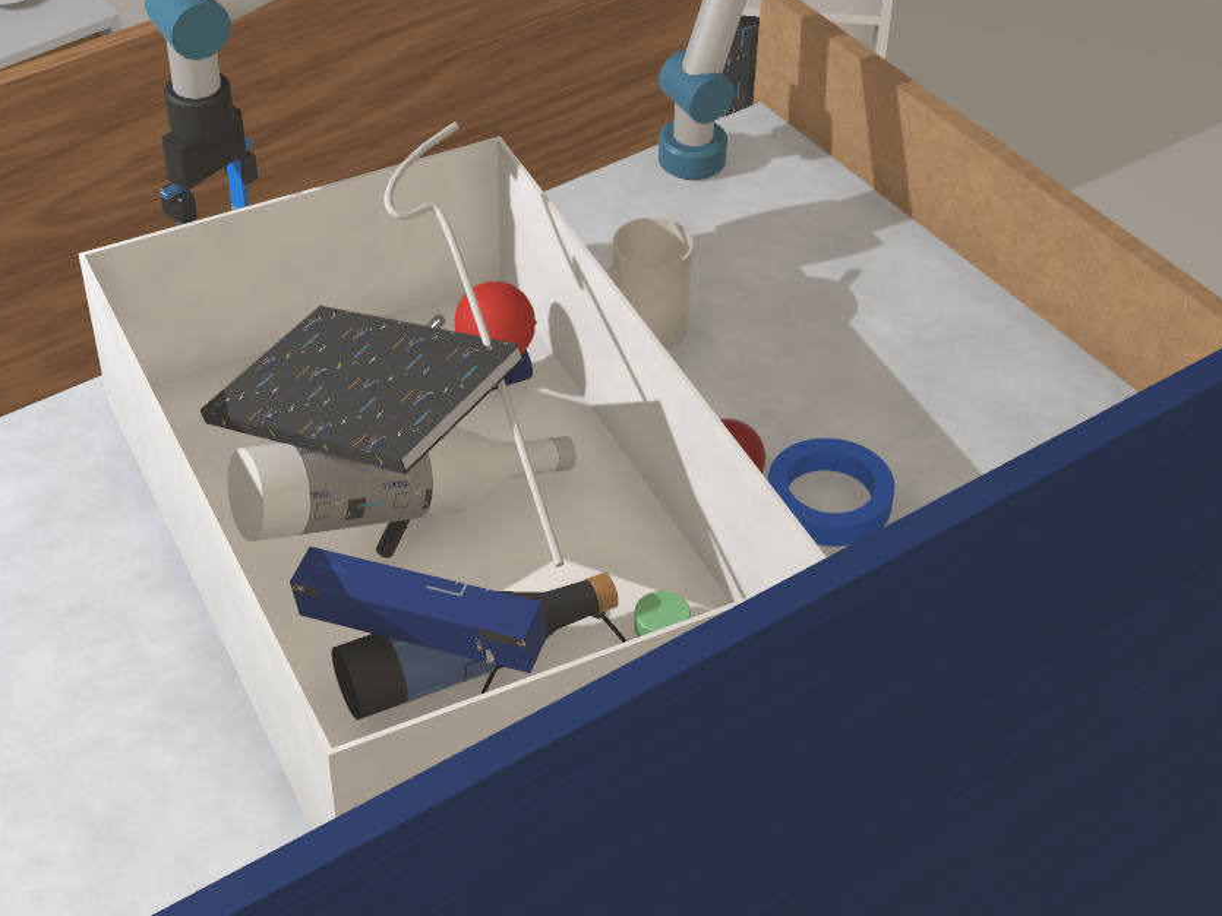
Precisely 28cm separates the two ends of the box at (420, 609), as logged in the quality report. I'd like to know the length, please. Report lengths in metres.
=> 0.28m.
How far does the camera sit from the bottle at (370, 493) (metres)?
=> 2.37m.
